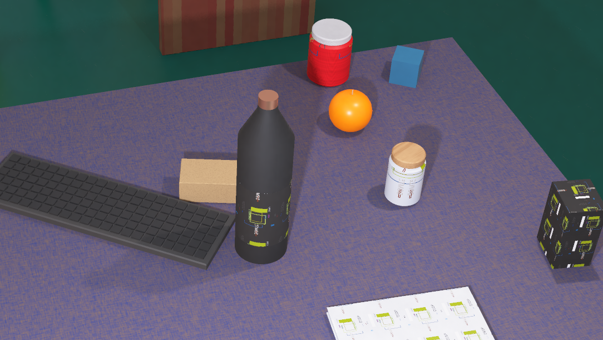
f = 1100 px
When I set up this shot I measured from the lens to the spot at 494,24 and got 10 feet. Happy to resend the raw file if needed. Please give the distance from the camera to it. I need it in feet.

10 feet

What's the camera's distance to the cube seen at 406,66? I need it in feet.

approximately 5.8 feet

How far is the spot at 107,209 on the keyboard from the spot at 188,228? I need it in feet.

approximately 0.4 feet

